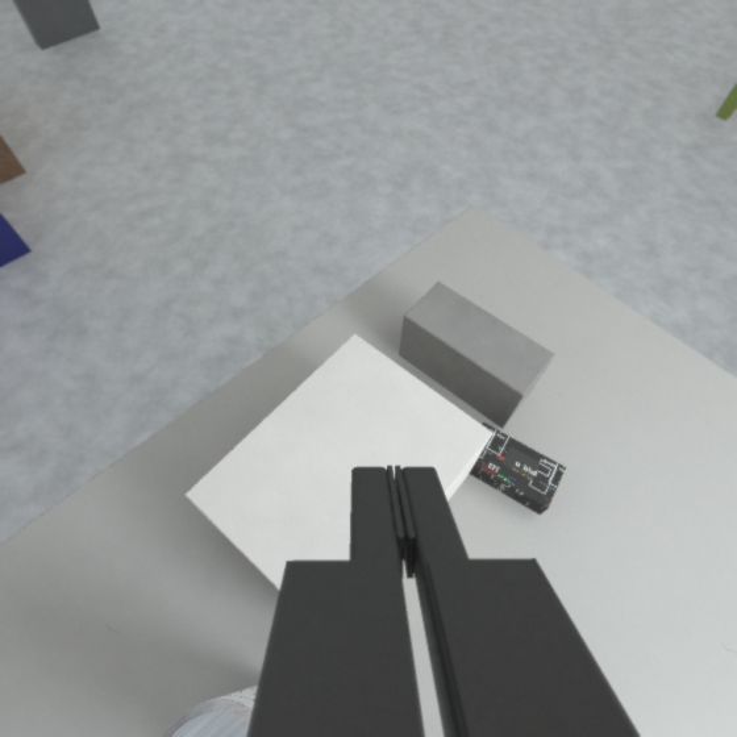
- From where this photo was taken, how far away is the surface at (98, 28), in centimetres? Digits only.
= 219.2
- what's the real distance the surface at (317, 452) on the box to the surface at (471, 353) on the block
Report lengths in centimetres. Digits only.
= 14.7
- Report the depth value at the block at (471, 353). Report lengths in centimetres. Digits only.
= 37.5
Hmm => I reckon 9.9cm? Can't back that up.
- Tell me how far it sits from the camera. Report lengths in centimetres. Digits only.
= 37.5
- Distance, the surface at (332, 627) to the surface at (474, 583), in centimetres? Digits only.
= 2.5
